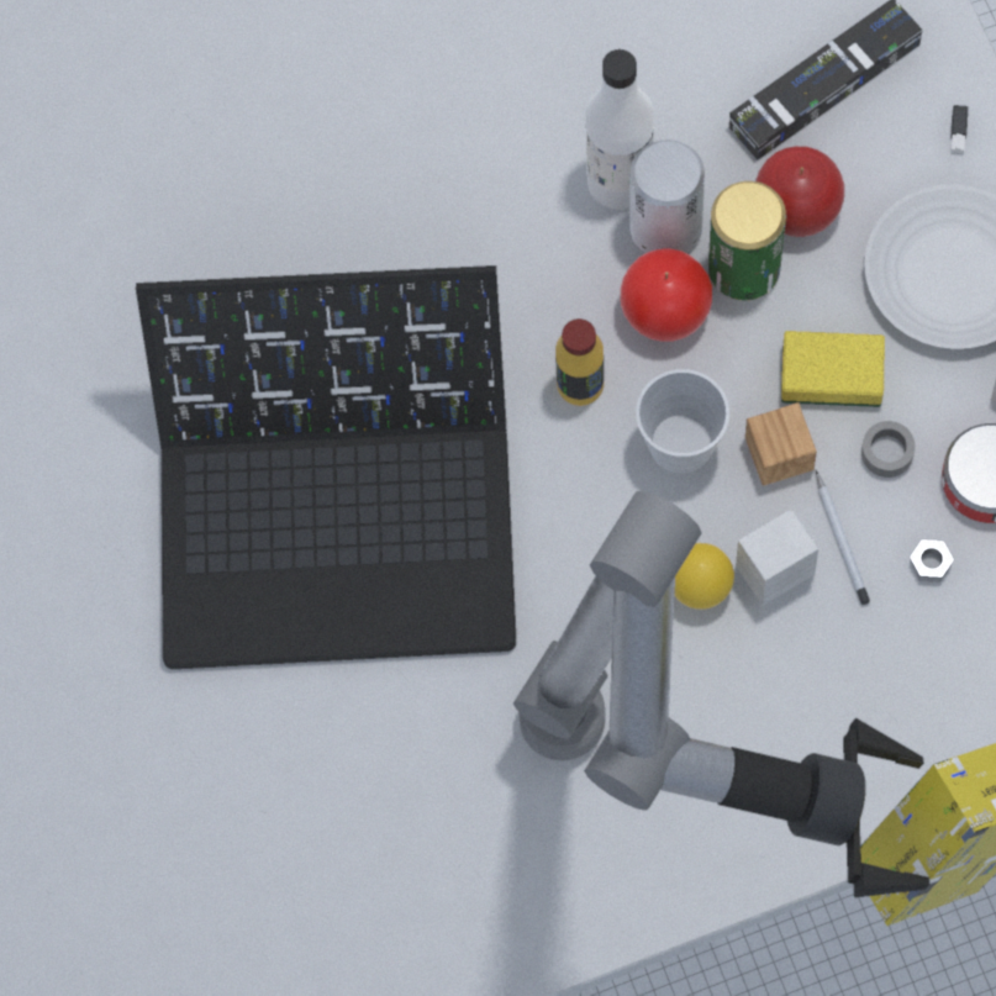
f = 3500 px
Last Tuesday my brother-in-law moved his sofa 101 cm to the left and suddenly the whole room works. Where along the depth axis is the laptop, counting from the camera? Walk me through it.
Actual size ≈ 30.6 cm
Endpoints: (162, 475), (508, 457)
Size in the image = √((508 − 162)² + (475 − 457)²) = 346 px
Distance = focal length × actual size / size in the image = 3500 × 30.6 / 346 = 309.5 cm
